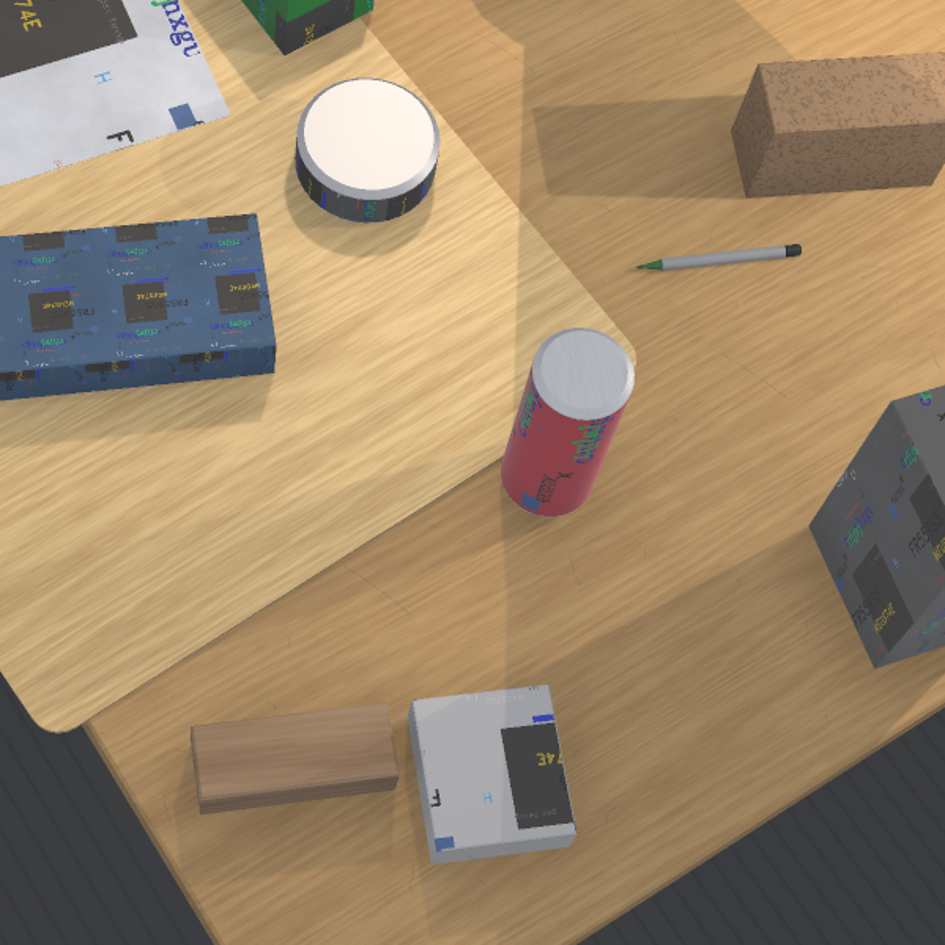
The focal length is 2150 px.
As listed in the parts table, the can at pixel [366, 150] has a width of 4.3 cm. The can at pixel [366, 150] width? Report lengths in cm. 4.3cm
